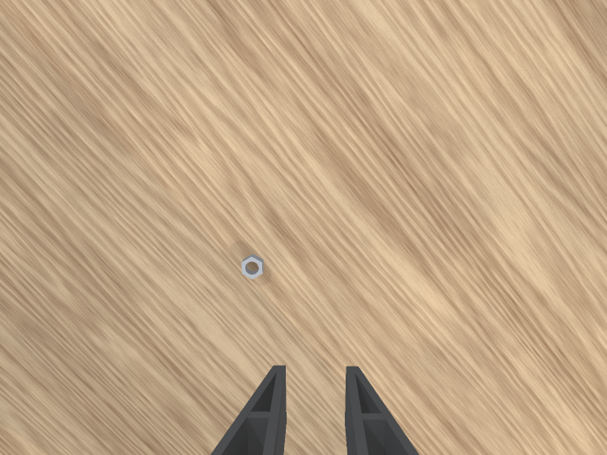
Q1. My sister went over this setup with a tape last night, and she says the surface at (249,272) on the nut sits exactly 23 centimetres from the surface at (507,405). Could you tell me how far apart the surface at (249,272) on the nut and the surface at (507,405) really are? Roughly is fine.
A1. 23 centimetres

